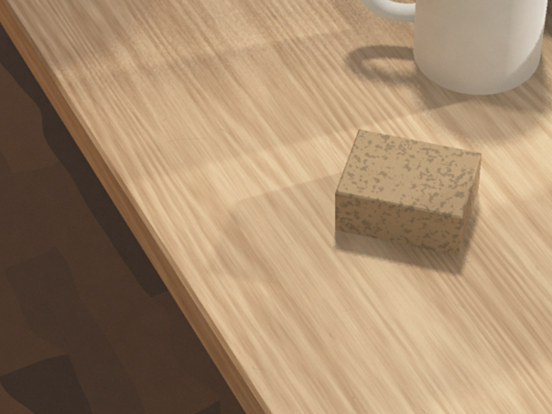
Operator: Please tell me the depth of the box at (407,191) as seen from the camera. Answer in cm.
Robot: 83.1 centimetres.
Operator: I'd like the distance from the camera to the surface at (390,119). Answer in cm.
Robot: 90.4 centimetres.
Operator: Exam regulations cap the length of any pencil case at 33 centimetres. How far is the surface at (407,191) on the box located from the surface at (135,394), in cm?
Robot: 92.6 centimetres.
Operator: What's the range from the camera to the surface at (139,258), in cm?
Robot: 183.3 centimetres.
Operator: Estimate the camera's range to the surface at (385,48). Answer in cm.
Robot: 94 centimetres.
